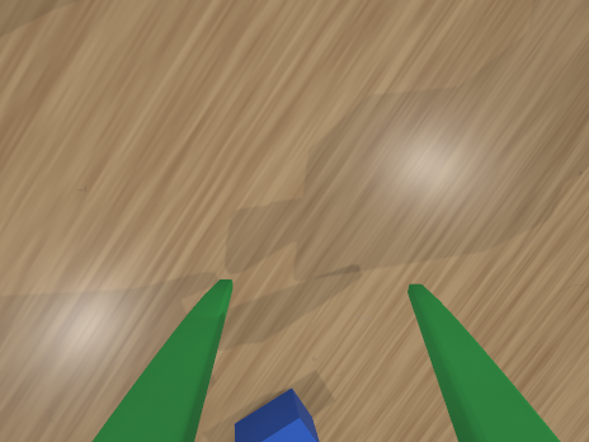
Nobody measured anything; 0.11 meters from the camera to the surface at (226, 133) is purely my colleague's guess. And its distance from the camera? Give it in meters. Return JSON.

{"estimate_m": 0.15}

